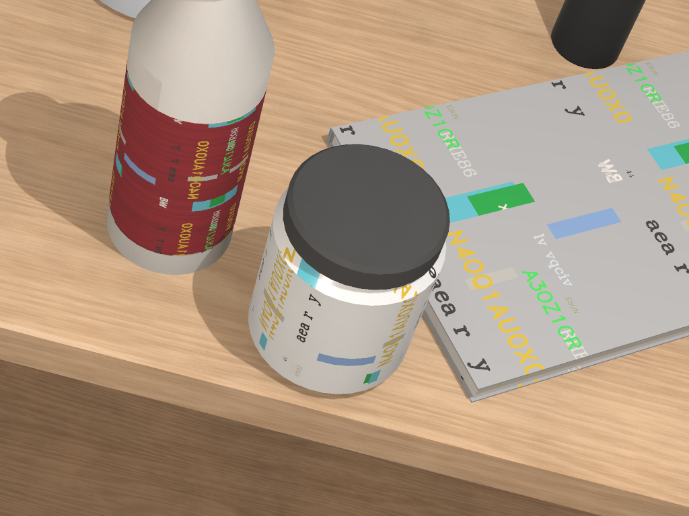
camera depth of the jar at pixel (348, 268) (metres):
0.635
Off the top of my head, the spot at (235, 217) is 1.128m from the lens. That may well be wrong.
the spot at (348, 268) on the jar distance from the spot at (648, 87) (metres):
0.296
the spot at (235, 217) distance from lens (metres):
0.734
